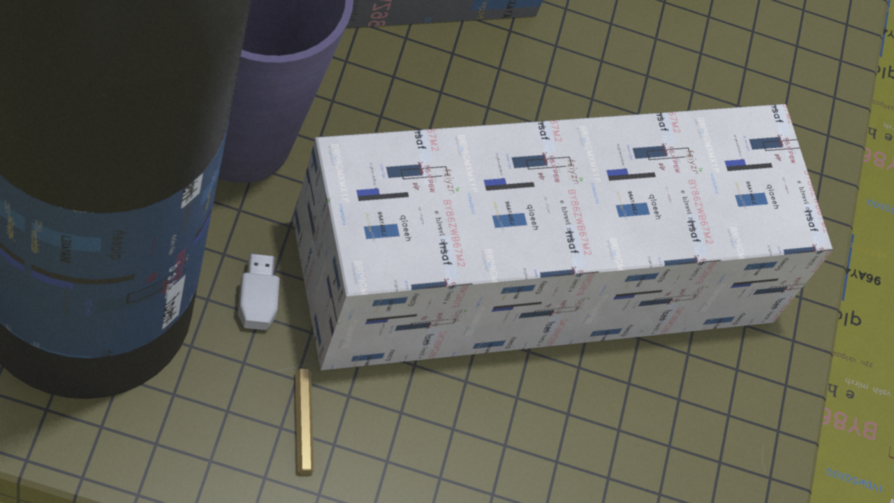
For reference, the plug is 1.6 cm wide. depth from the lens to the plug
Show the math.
Actual span = 1.6 cm, as given
Edges: (239, 290), (277, 293)
Span in pixels = √((277 − 239)² + (293 − 290)²) = 38 px
Focal length ≈ 1850 px
Distance = focal length × actual span / span in pixels = 1850 × 1.6 / 38 = 77.9 cm
